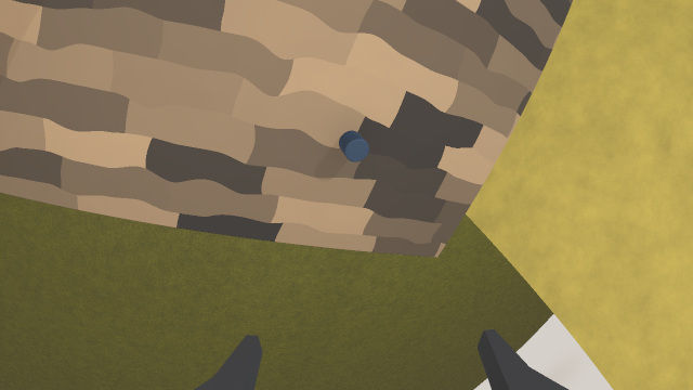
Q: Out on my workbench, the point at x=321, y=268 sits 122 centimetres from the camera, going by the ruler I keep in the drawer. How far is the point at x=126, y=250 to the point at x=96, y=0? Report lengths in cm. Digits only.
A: 100.8
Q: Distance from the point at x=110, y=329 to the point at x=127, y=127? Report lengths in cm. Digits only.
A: 138.9
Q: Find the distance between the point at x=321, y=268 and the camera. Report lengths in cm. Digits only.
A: 122
